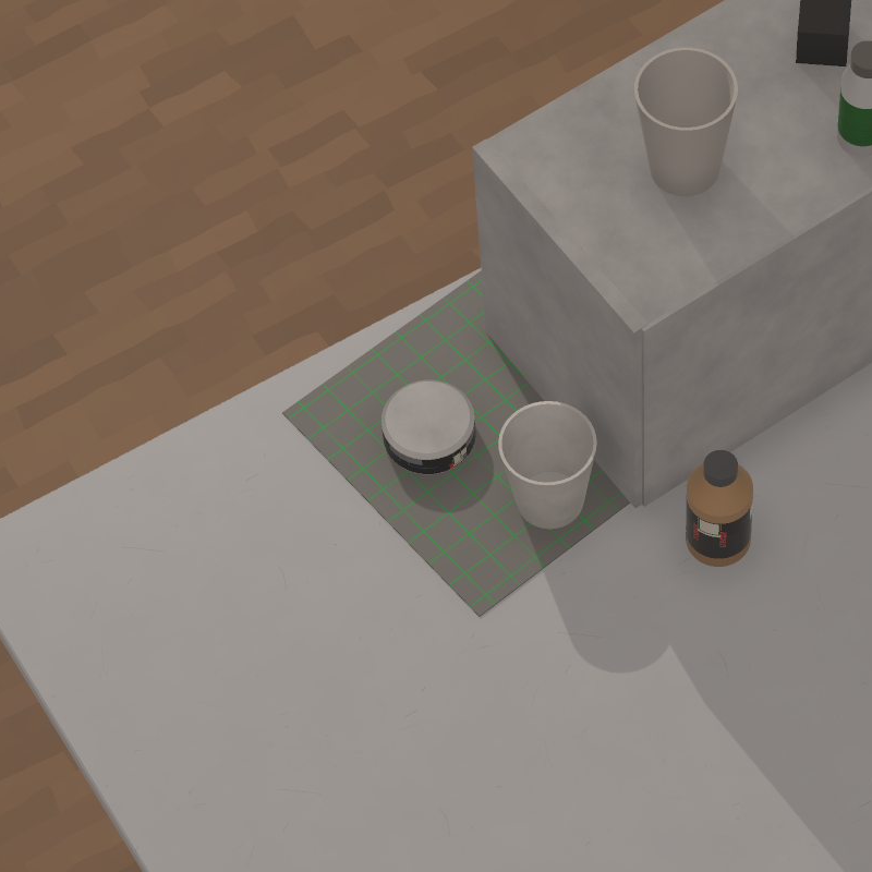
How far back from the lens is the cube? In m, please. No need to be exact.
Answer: 3 m
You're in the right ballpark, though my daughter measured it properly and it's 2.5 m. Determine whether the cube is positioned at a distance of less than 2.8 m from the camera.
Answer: yes
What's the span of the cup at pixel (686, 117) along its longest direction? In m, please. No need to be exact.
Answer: 0.1 m
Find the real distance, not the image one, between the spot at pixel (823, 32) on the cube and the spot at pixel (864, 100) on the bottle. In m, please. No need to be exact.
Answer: 0.1 m
